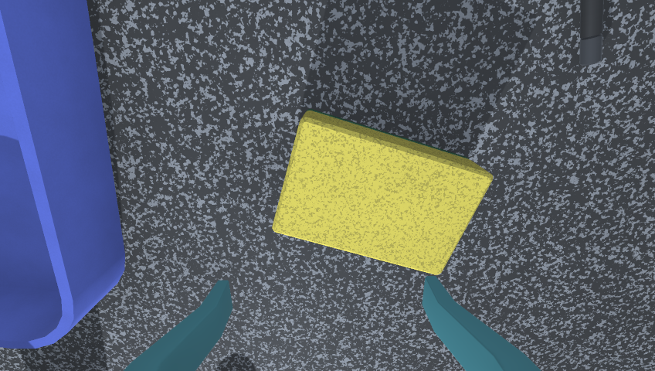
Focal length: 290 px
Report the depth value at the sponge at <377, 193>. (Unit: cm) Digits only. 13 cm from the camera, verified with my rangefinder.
13
